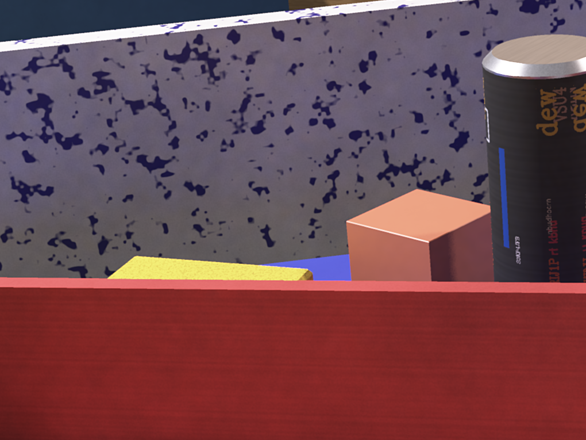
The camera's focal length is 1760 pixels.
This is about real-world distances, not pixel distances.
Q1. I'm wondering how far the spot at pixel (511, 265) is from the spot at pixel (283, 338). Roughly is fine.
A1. ~12 centimetres

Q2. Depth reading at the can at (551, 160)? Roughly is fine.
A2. ~71 centimetres

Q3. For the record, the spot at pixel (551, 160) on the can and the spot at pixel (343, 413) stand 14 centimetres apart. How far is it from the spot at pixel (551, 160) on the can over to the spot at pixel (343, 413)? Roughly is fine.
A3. 14 centimetres

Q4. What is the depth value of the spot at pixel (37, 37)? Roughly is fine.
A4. ~209 centimetres

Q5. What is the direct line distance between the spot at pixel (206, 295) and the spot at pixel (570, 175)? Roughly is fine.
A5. ~16 centimetres

